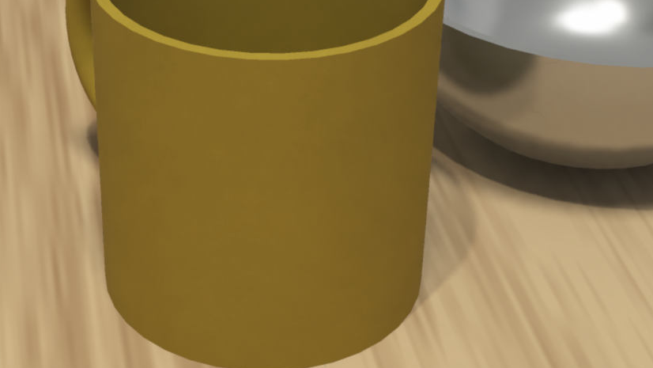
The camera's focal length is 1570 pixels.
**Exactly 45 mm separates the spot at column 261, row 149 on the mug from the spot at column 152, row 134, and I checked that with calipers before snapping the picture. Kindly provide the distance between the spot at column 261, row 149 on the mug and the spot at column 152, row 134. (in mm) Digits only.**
45

